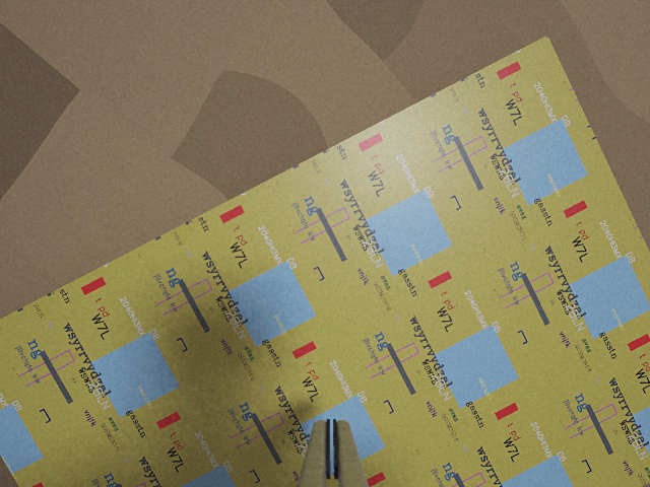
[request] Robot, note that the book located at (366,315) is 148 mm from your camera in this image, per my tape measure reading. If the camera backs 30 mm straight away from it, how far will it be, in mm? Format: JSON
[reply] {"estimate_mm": 178}
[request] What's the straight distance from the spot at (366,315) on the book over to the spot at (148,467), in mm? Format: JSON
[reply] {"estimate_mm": 105}
